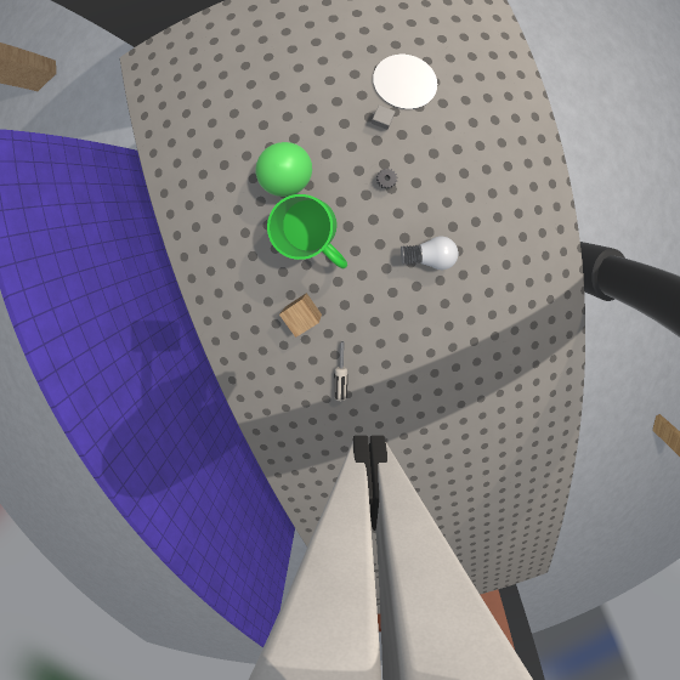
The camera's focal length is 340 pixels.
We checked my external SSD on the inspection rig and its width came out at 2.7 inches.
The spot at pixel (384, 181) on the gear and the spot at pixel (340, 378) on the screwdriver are 11.4 inches apart.
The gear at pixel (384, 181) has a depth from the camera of 16.1 inches.
